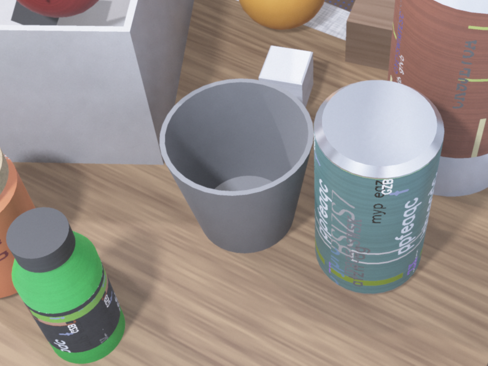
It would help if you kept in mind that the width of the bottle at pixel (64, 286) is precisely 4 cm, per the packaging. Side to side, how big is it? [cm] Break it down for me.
Real span ≈ 4.0 cm (as stated)
There's nothing to calculate: the width is 4.0 cm.
